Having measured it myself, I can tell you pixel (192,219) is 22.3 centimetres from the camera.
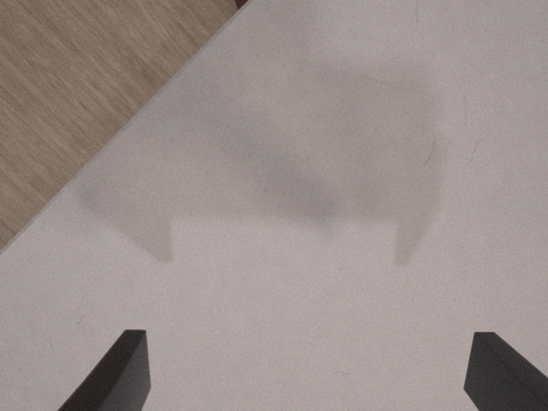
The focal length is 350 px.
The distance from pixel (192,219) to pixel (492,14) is 21 centimetres.
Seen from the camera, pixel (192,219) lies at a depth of 22.3 centimetres.
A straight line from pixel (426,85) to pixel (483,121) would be 4.2 centimetres long.
